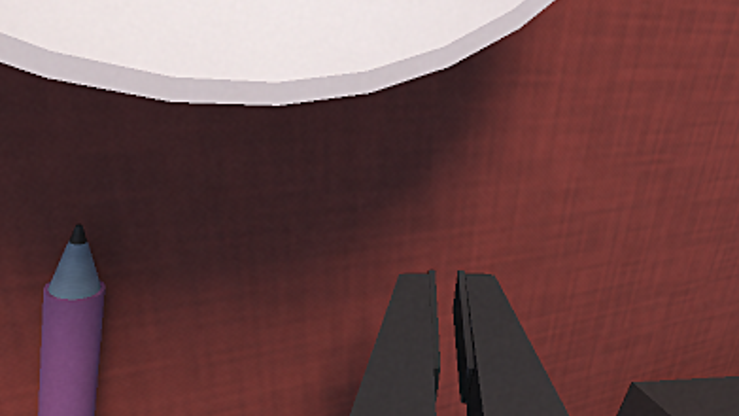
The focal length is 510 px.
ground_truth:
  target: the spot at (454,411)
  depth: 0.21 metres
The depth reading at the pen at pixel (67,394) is 0.14 metres.
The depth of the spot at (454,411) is 0.21 metres.
